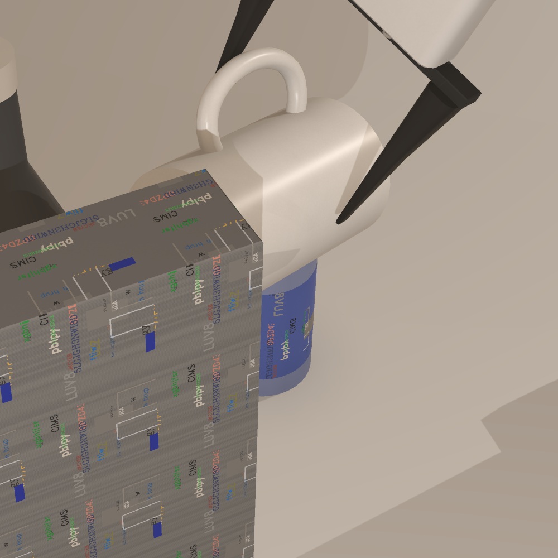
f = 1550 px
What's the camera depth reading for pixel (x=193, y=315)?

About 61.2 cm.

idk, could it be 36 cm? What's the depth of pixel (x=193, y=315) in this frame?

About 61.2 cm.

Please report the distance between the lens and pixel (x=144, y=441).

About 64.6 cm.

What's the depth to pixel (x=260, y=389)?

About 93.3 cm.

